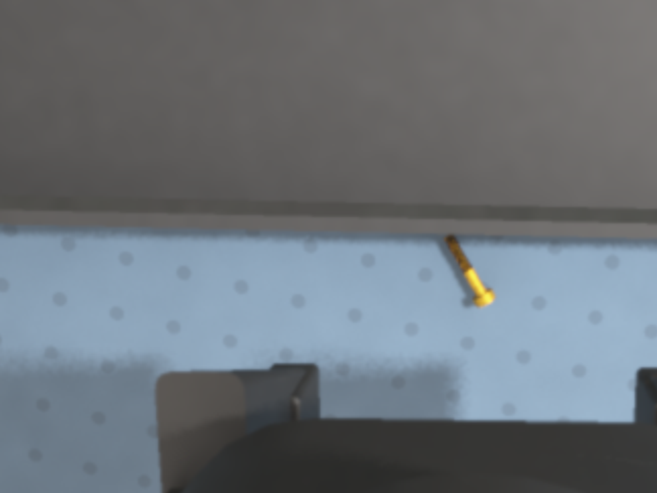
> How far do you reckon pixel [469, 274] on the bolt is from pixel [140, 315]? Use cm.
8.6 cm
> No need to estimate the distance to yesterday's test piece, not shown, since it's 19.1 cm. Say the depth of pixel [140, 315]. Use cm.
24 cm
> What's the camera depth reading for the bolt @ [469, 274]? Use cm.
21.9 cm
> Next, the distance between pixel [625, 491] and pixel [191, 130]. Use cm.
15.9 cm
